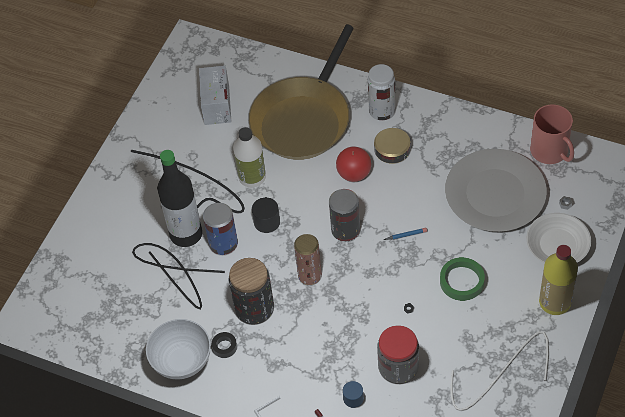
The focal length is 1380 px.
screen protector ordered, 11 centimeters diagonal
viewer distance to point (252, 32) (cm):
431
